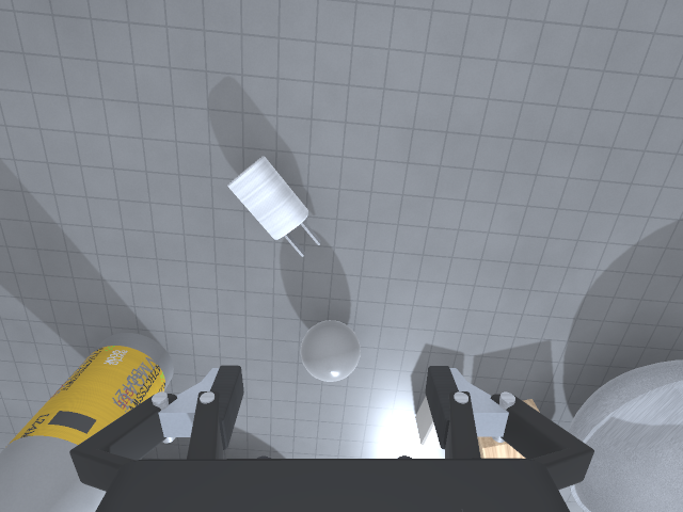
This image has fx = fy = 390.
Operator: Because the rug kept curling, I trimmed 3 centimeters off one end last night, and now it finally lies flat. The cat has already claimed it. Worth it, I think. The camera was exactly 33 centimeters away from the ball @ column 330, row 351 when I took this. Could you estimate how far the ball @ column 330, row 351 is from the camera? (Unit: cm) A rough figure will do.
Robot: 33
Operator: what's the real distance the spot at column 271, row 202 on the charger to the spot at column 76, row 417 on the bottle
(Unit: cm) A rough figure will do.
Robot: 22
